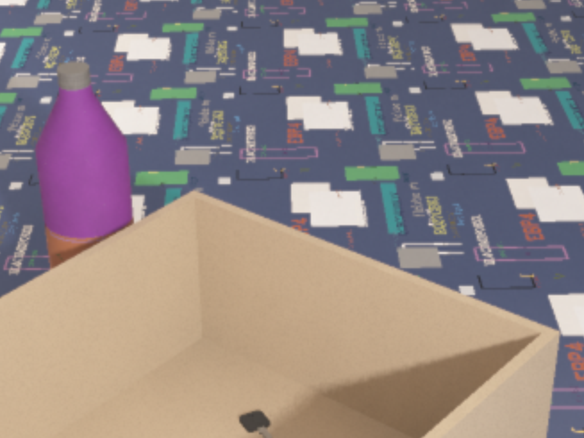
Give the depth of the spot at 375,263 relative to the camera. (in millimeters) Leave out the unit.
1120
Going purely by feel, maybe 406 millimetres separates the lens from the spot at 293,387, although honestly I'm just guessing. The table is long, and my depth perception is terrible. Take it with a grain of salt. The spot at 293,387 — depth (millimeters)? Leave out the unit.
1238
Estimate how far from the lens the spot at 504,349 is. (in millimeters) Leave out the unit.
1057
